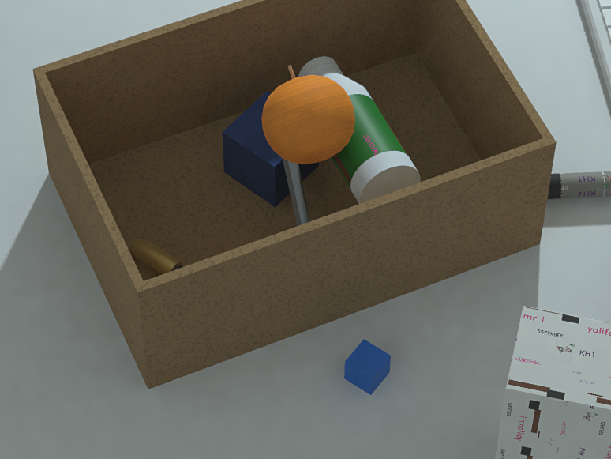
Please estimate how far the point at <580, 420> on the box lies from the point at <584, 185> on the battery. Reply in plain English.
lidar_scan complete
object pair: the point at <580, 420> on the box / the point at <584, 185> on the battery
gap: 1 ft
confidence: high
Straight-line distance, the point at <580, 420> on the box to the point at <584, 185> on the battery: 1 ft.
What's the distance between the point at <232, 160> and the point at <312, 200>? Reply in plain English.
A straight line from the point at <232, 160> to the point at <312, 200> would be 0.2 ft long.
